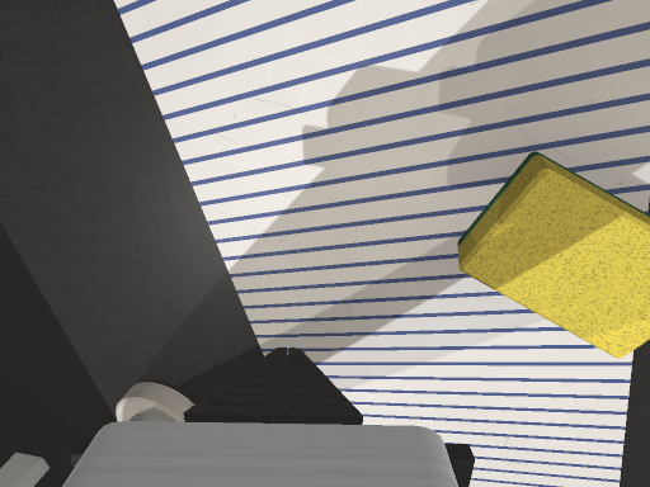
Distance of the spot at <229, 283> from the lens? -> 0.294 metres from the camera.
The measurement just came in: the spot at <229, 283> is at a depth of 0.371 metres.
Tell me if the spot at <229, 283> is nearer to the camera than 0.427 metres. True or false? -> True
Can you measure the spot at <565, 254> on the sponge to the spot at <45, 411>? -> Straight line: 3.089 metres.
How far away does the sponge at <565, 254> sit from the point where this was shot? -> That's 0.234 metres.
